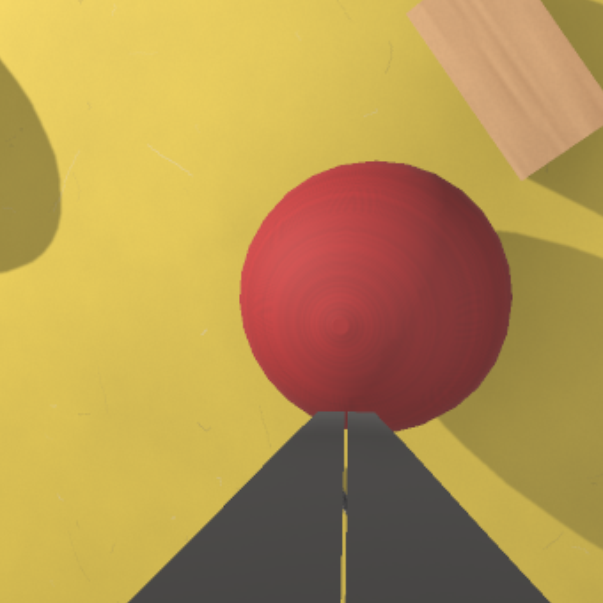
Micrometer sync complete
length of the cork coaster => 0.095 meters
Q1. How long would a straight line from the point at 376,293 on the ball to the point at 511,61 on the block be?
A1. The direct distance between the point at 376,293 on the ball and the point at 511,61 on the block works out to 0.066 meters.

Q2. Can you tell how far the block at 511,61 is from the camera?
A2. The block at 511,61 has a depth from the camera of 0.171 meters.

